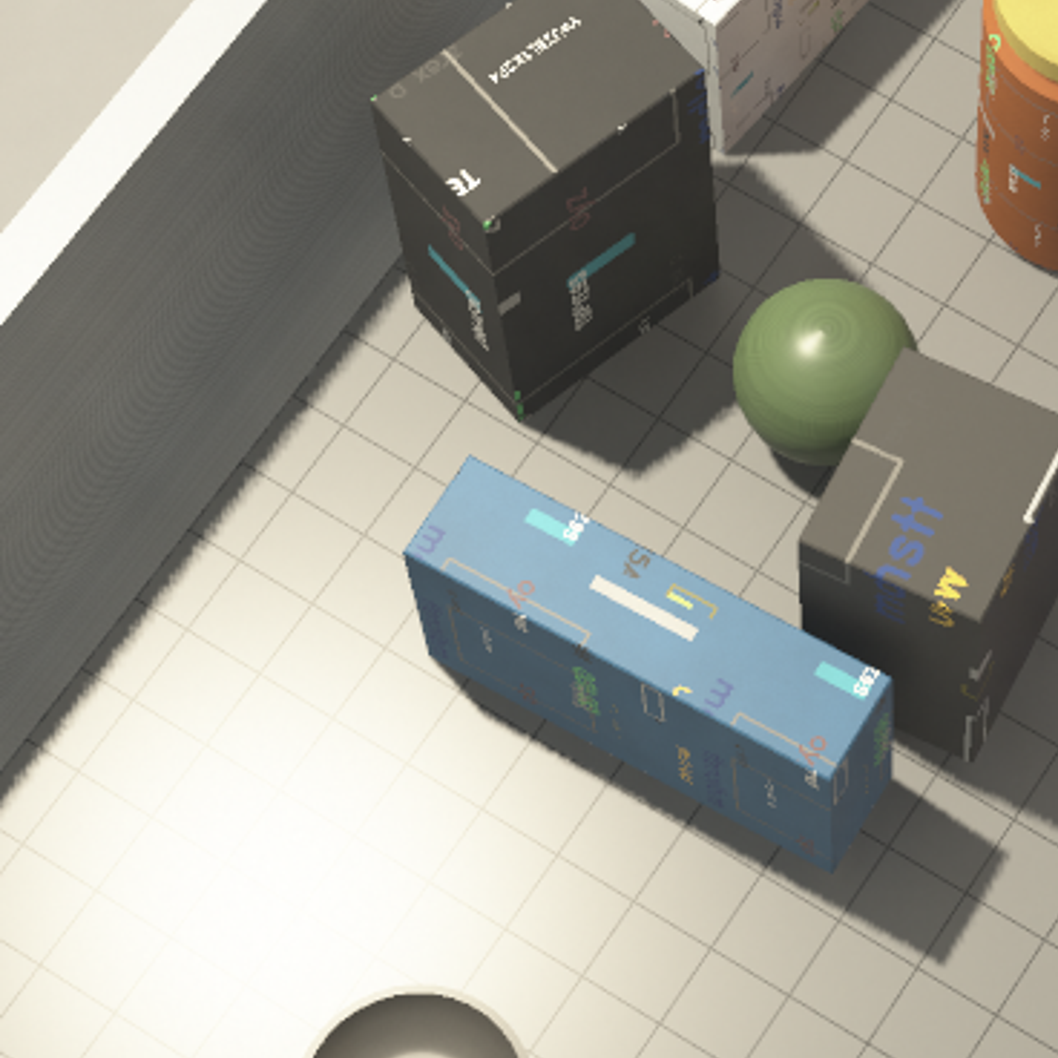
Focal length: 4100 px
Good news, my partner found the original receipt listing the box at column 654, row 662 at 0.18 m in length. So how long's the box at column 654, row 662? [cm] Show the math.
True span = 18.0 cm (given)
No estimate is needed, so the answer is 18.0 cm.
